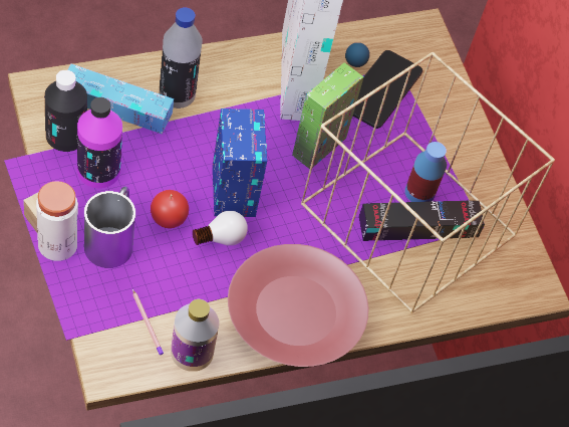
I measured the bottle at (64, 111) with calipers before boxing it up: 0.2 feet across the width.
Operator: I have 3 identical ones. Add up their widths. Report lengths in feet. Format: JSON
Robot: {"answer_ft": 0.6}
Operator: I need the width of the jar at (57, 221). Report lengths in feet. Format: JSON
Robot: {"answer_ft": 0.2}
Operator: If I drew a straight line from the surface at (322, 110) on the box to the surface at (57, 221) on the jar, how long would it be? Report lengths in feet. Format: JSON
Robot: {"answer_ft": 1.4}
